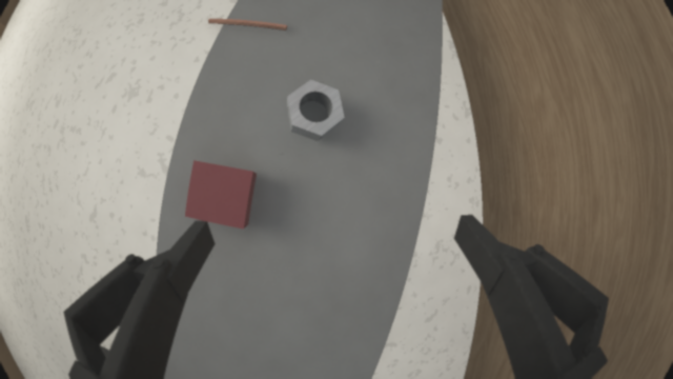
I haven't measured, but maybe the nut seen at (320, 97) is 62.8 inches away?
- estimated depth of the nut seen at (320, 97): 6.8 inches
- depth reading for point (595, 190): 9.9 inches
